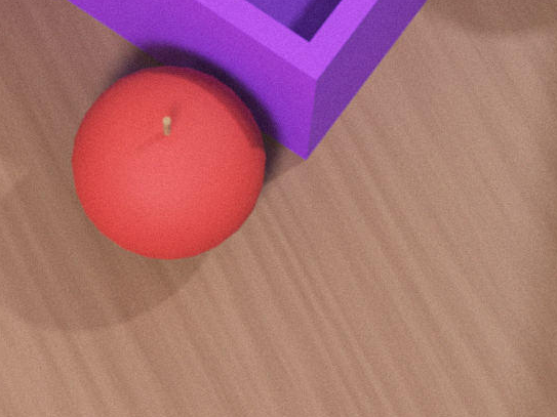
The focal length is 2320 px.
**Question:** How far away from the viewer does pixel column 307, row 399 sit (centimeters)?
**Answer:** Approx. 77.9 centimetres.

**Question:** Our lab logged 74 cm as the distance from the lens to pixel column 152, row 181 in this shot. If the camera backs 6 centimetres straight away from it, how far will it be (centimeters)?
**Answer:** 80 centimetres.

